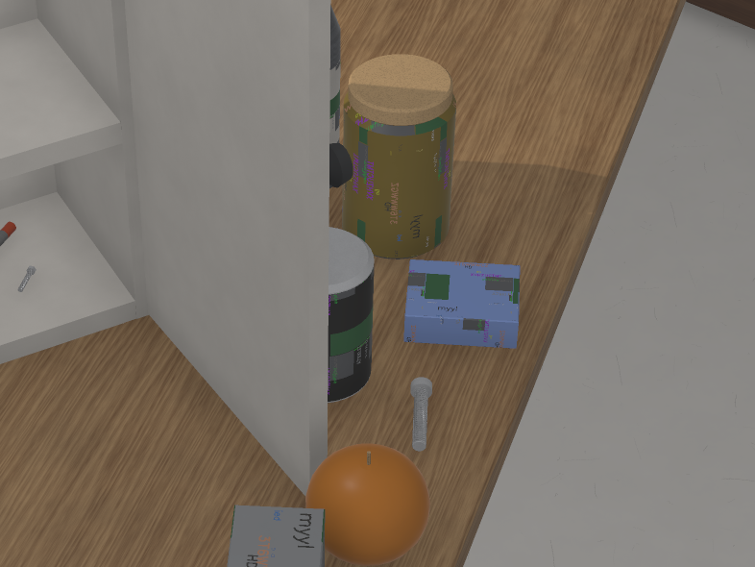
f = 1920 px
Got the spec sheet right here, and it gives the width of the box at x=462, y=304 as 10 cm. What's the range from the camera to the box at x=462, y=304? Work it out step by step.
True size ≈ 10.0 cm, as given
Endpoints: (406, 300), (518, 307)
Size in the image = √((518 − 406)² + (307 − 300)²) = 112 px
Depth = focal length × true size ÷ size in the image = 1920 × 10.0 ÷ 112 = 171.4 cm
